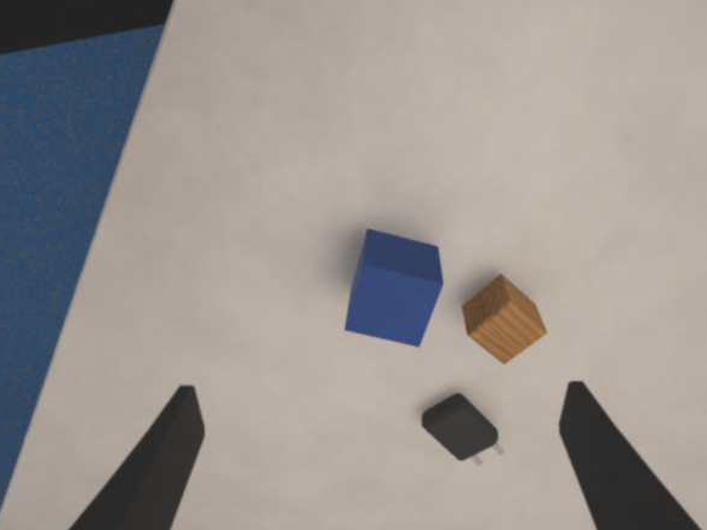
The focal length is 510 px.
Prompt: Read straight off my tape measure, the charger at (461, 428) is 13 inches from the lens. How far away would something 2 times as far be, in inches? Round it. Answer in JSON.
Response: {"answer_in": 26}

